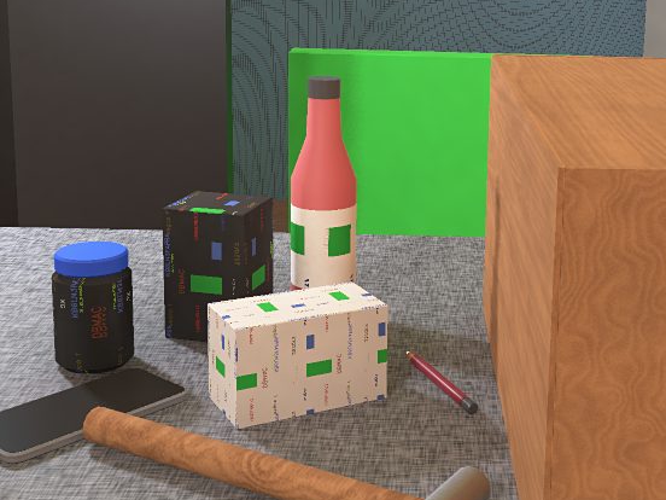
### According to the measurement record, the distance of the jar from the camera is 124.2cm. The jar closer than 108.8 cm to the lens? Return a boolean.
false

